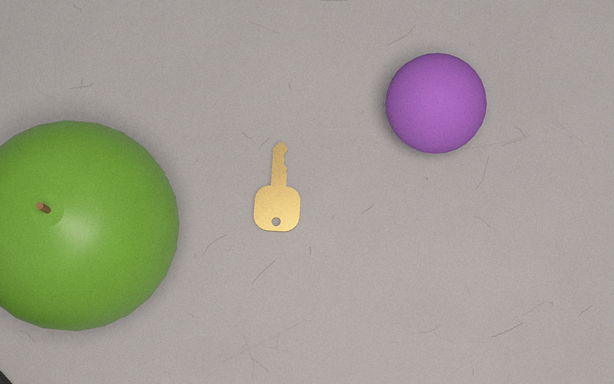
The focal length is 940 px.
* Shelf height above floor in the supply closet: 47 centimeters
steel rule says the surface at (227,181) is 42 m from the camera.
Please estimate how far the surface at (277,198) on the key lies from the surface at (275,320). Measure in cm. 5.3 centimeters
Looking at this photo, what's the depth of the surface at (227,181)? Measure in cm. I think there's been a mix-up: it looks like 41.8 centimeters, not 42 m.
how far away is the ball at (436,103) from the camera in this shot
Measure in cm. 38.2 centimeters
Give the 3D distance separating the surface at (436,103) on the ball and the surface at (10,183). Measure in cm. 16.8 centimeters
